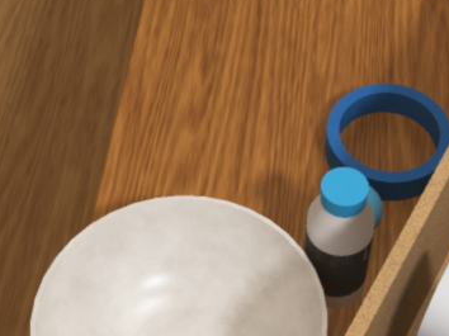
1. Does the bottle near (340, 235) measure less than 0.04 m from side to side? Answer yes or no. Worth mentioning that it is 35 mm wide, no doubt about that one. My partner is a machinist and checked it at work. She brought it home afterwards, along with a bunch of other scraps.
Yes
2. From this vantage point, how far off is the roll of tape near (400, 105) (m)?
0.746 m
